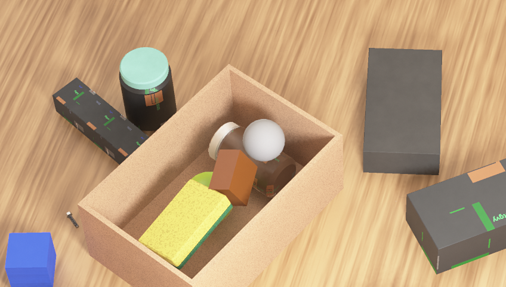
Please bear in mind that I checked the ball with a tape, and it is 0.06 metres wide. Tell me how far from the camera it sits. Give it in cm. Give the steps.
Actual size = 6.0 cm (from the question)
Opposite edges: (243, 140), (284, 140)
Size in the image = 284 - 243 = 41 px
Focal length ≈ 1620 px
Distance from the camera = focal length * actual size / size in the image = 1620 * 6.0 / 41 = 237.1 cm
